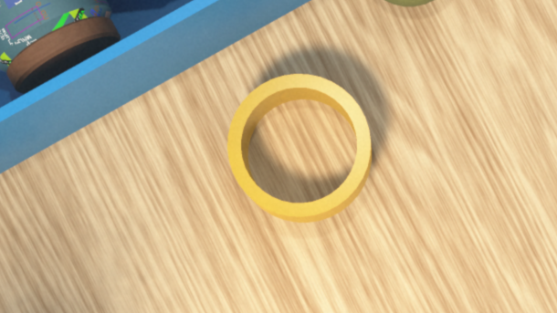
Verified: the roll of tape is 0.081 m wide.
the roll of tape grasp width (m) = 0.081
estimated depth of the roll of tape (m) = 0.824
